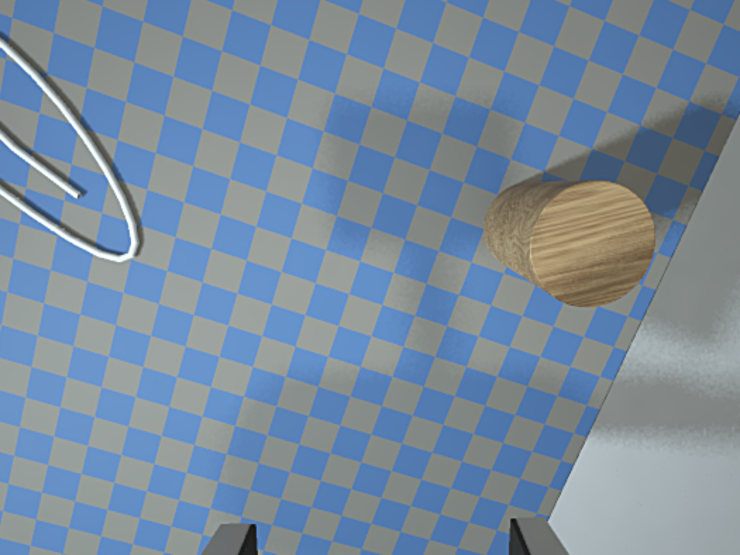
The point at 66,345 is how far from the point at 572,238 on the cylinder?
roughly 27.7 cm

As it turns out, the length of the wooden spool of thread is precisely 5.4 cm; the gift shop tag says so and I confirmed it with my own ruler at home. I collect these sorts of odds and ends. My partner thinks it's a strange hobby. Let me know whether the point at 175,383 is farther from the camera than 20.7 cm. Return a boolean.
true

